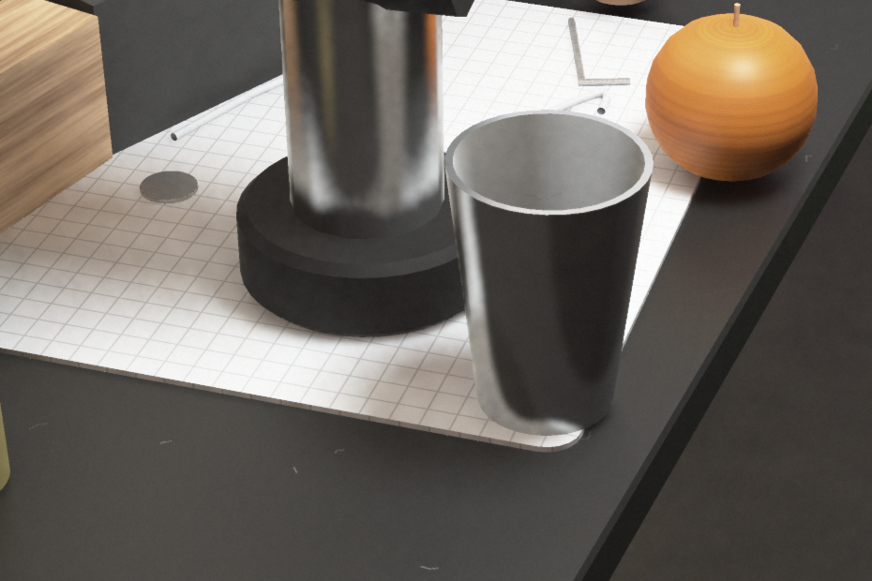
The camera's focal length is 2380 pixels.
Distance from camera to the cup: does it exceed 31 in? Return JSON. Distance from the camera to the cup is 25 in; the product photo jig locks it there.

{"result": false}

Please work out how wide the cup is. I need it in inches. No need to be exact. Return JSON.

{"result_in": 2}

